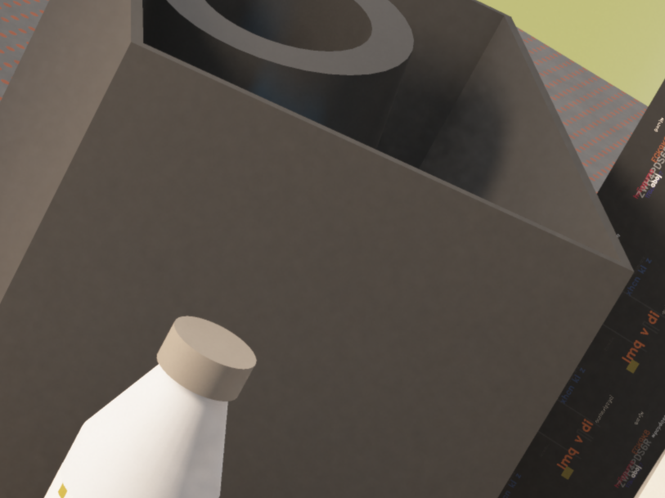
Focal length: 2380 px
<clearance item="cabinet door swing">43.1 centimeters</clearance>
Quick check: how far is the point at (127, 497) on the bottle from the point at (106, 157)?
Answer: 12.6 centimeters
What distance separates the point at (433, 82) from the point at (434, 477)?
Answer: 30.2 centimeters
